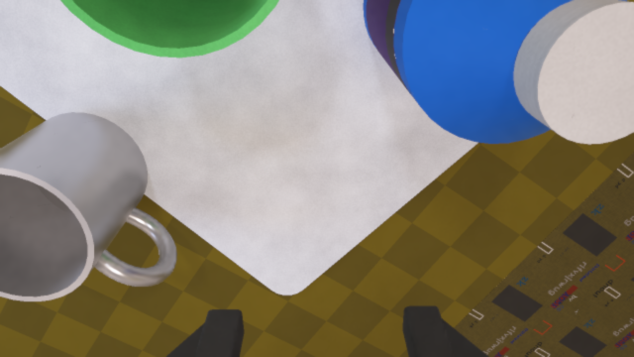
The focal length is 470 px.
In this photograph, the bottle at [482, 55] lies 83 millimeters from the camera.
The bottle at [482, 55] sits 83 millimeters from the camera.
